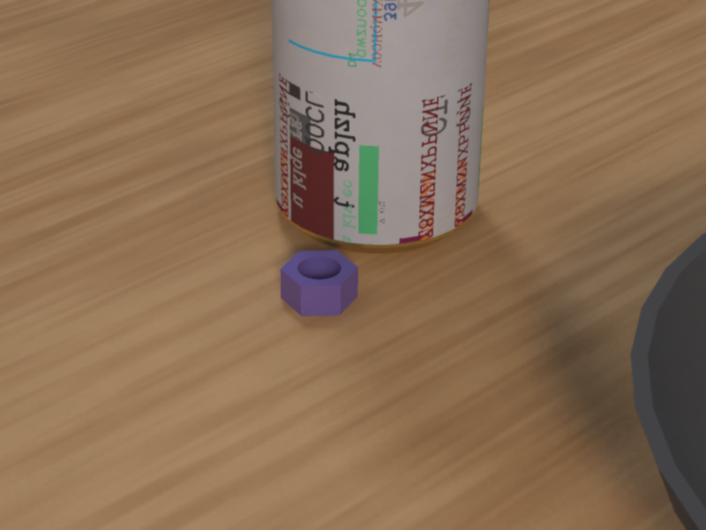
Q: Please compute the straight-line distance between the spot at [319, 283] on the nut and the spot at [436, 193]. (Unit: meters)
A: 0.041
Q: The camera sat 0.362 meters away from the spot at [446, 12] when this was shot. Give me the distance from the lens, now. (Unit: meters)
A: 0.362
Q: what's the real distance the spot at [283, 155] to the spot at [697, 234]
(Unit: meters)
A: 0.109
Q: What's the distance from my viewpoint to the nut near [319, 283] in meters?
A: 0.366
